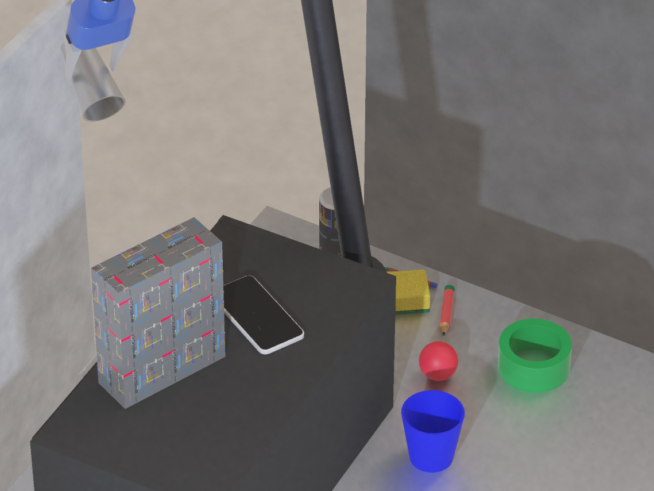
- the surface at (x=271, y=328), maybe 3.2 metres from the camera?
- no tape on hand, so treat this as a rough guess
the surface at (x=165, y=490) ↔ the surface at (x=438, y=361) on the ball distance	0.6 metres
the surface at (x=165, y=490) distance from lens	3.8 metres
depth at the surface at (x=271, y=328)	4 metres
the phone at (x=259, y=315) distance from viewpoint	4 metres
